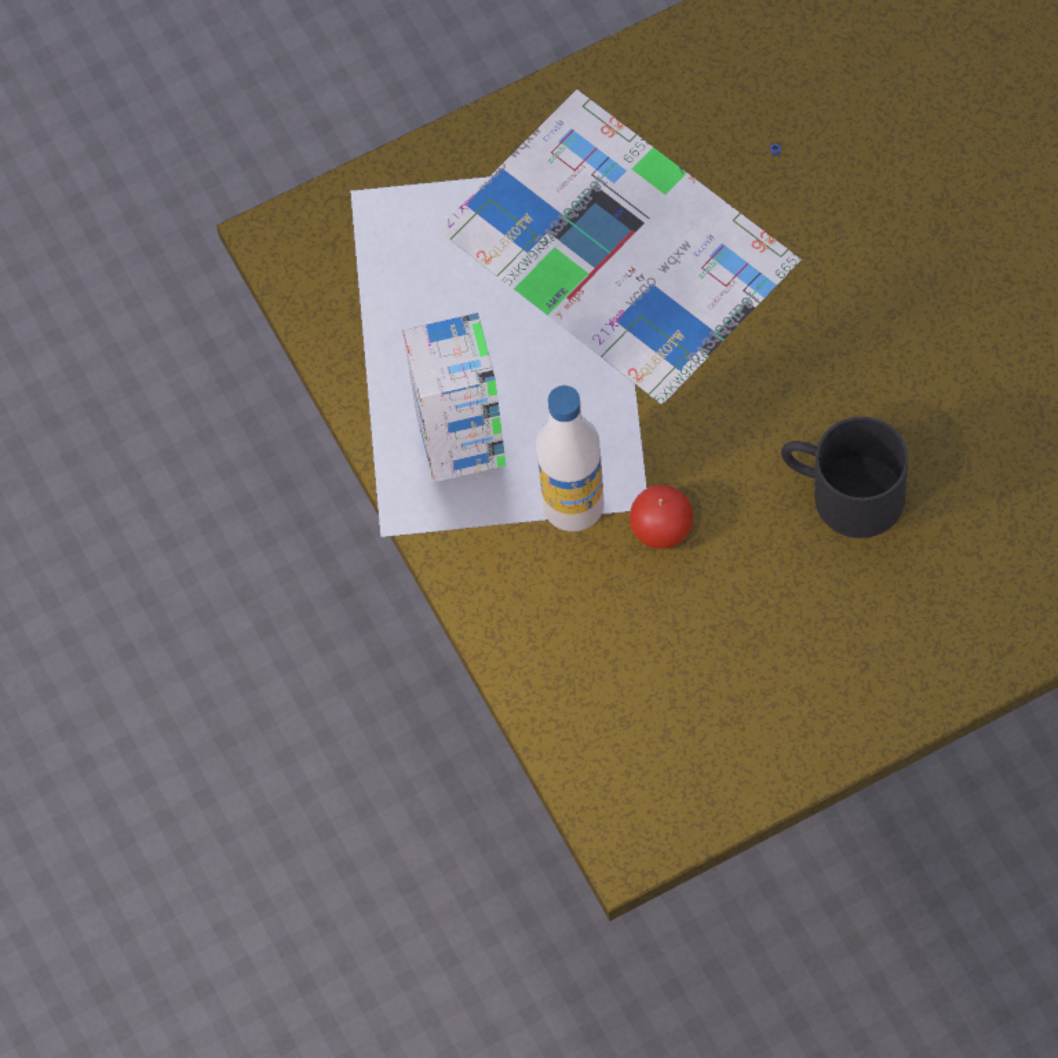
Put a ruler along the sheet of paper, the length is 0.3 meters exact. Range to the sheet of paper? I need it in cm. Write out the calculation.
Real size = 30.0 cm (as stated)
Endpoints: (508, 158), (731, 331)
Apparent size = sqrt((731 - 508)^2 + (331 - 158)^2) = 282 px
Focal length: about 4520 px
Depth = focal length * real size / apparent size = 4520 * 30.0 / 282 = 480.9 cm
